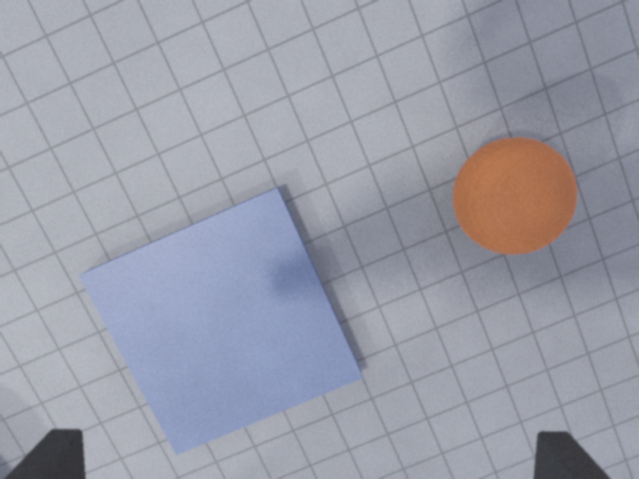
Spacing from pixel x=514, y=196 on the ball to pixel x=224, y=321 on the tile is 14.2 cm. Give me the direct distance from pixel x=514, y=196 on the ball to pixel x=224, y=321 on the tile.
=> 14.2 cm
